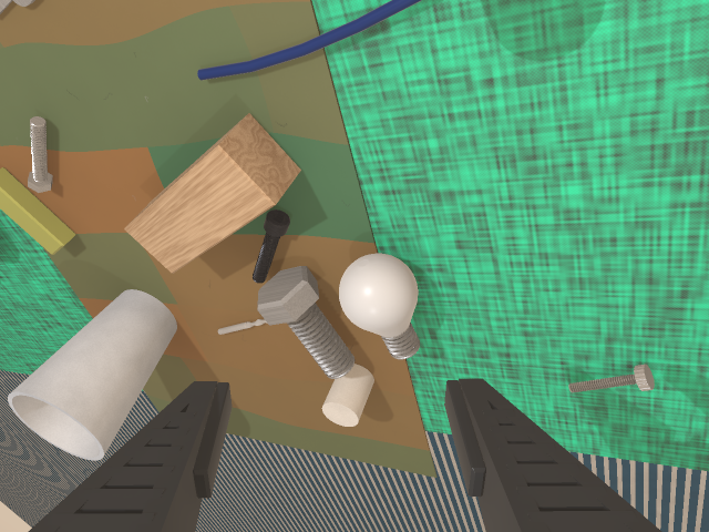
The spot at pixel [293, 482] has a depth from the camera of 235 cm.
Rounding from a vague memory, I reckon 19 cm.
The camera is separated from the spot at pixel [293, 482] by 235 cm.
